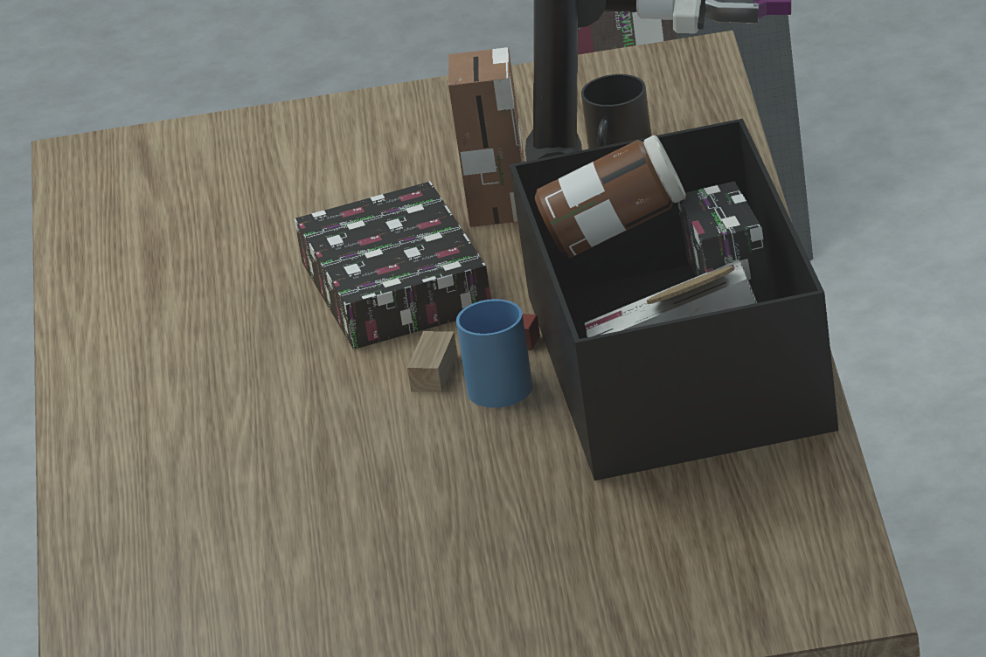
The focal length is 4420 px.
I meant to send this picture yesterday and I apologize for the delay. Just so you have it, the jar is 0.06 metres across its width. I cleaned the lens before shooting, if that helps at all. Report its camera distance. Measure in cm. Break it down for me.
Physical span = 6.0 cm (your figure)
Edges: (592, 161), (626, 230)
Span in the image = sqrt((626 - 592)^2 + (230 - 161)^2) = 77 px
Distance from the camera = focal length * physical span / span in the image = 4420 * 6.0 / 77 = 344.4 cm
